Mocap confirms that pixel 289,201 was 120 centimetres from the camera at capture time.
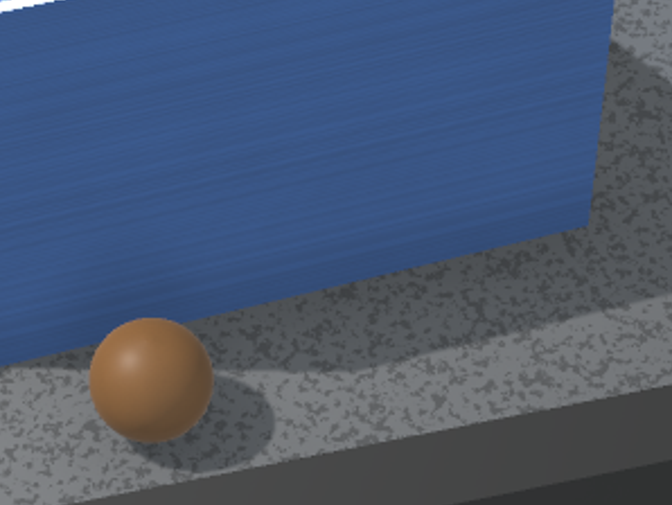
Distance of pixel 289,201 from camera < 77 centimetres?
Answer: no
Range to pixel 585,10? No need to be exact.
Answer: 117 centimetres.
